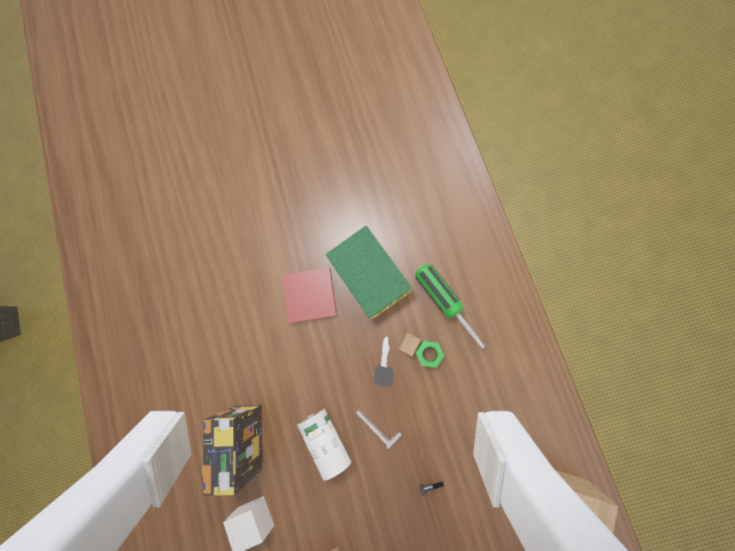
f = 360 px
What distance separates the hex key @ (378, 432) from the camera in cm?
about 38.9 cm
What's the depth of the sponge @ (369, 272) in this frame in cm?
about 39.2 cm
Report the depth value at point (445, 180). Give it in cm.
about 42.6 cm
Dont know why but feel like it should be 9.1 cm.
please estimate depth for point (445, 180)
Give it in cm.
about 42.6 cm
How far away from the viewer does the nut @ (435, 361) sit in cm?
about 38.4 cm
